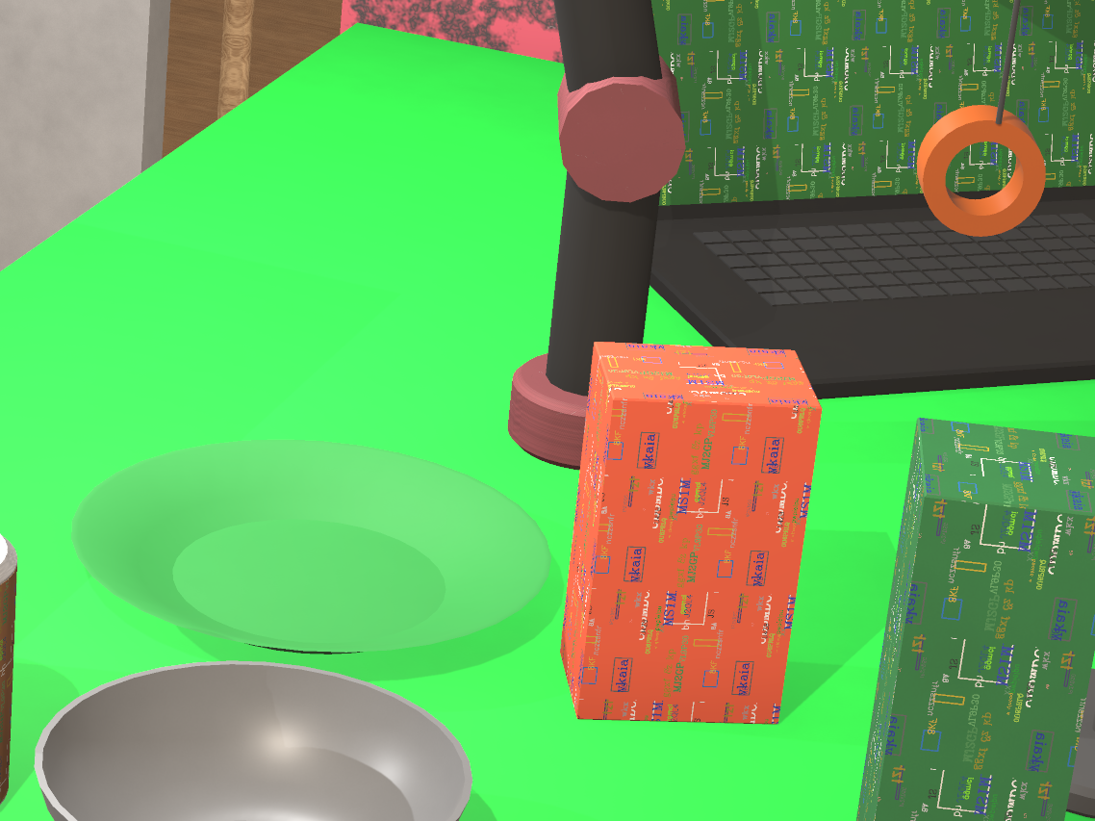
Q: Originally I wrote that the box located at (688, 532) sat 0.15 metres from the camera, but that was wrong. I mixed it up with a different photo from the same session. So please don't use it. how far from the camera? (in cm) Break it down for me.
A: True span ≈ 10.1 cm
Endpoints: (575, 522), (801, 547)
Span in pixels = √((801 − 575)² + (547 − 522)²) = 227 px
Focal length ≈ 3490 px
Distance from the camera = focal length × true span / span in pixels = 3490 × 10.1 / 227 = 155.3 cm
